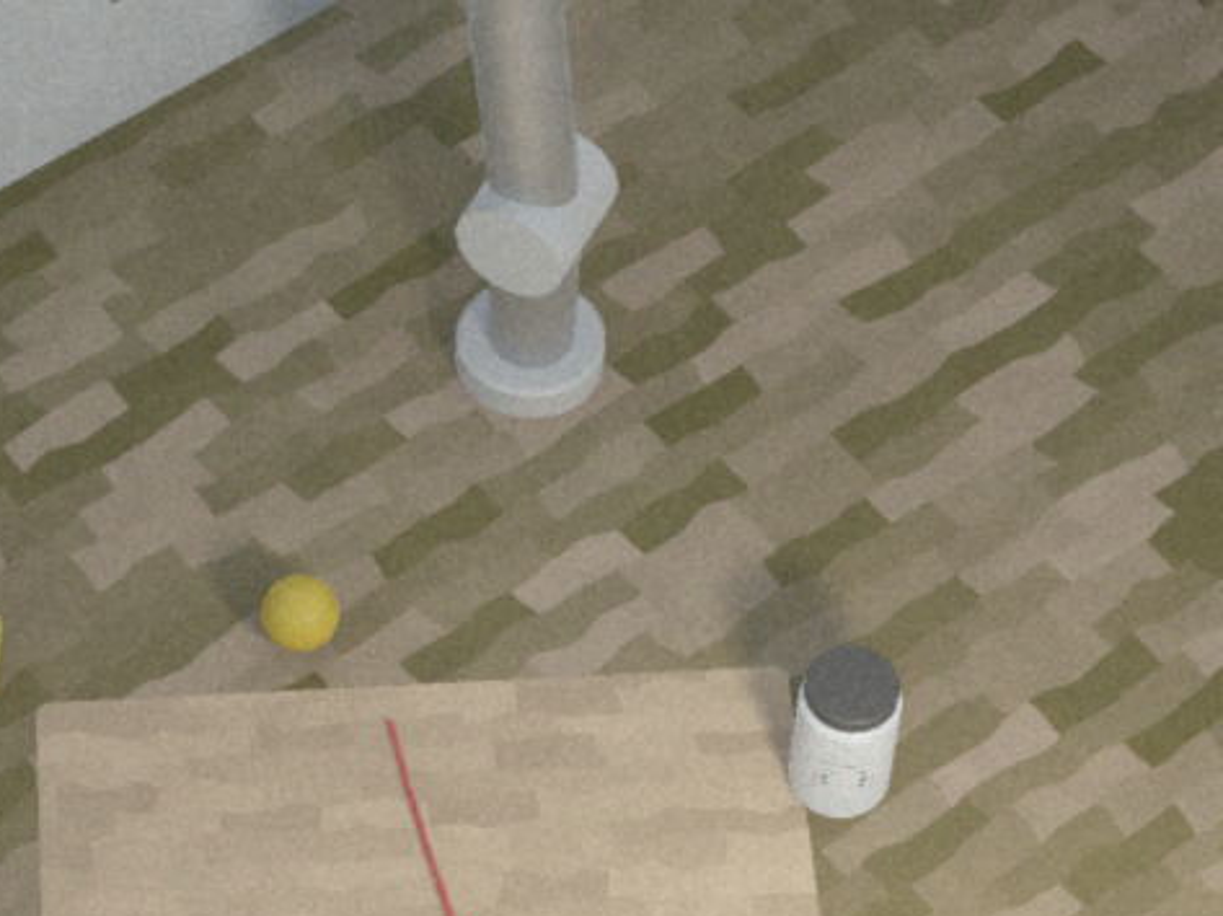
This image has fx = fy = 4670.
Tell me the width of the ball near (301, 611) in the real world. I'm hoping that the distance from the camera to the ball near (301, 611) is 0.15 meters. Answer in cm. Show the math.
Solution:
Distance ~ 343.0 cm
Opposite edges: (274, 639), (327, 586)
Size in pixels = sqrt((327 - 274)**2 + (639 - 586)**2) = 75 px
True size = distance * size in pixels / focal length = 343.0 * 75 / 4670 = 5.5 cm
